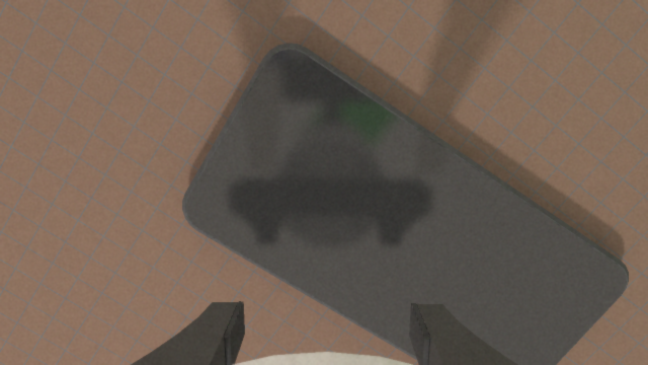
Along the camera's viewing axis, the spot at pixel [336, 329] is 6 inches out.
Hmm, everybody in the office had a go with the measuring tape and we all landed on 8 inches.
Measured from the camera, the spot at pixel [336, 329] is 8 inches away.
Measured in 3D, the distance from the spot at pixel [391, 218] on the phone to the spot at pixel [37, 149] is 7 inches.
